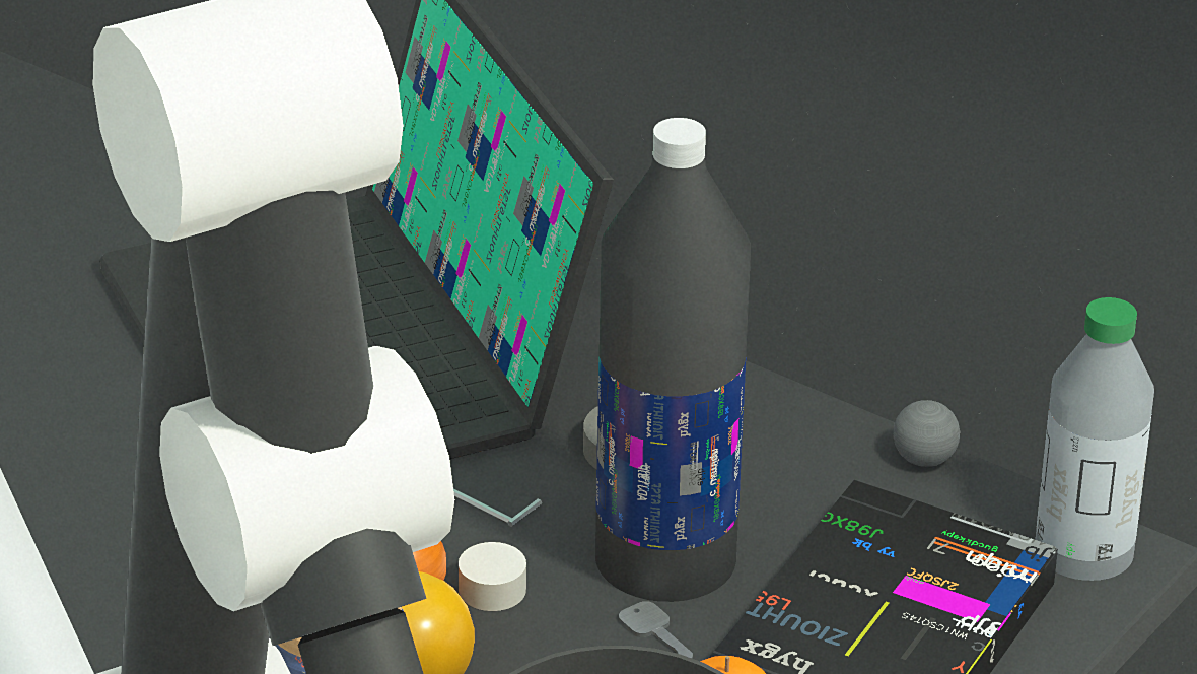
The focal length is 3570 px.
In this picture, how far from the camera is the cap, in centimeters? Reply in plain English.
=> It's 217 cm away.
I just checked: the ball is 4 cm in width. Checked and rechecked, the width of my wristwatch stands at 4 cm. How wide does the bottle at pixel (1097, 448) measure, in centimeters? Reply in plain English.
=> 6 cm
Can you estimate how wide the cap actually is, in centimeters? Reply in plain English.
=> 4 cm
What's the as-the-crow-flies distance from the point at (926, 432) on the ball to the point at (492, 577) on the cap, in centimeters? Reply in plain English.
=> I get 29 cm.
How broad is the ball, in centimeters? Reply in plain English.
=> That's given as 4 cm.
